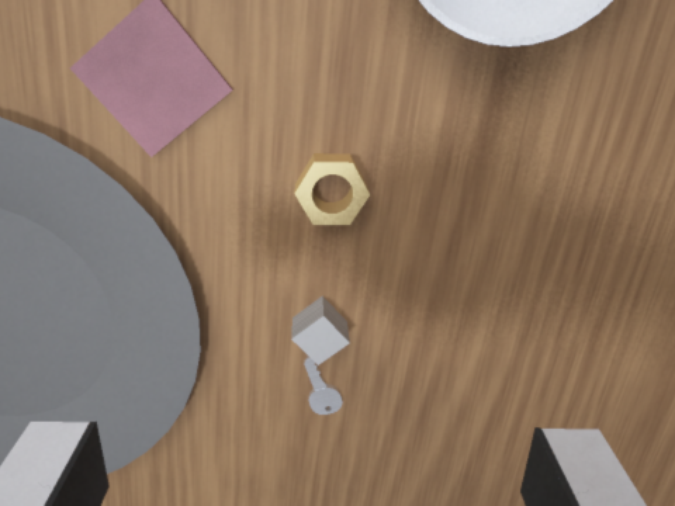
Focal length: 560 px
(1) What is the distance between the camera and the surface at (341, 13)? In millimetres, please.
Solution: 257 millimeters
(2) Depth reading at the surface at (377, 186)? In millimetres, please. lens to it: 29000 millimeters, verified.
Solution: Roughly 292 millimeters. The 29000 millimeters figure must have the wrong number or unit.
